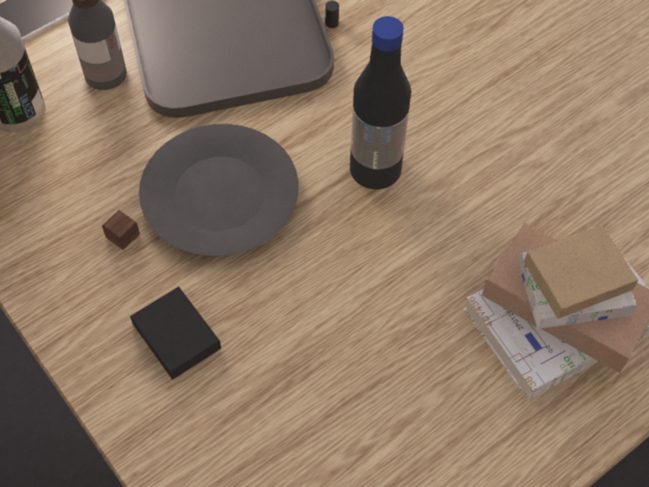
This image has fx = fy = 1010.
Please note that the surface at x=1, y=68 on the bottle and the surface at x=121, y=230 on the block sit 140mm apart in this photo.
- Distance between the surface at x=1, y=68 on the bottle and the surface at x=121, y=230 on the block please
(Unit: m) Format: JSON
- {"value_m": 0.14}
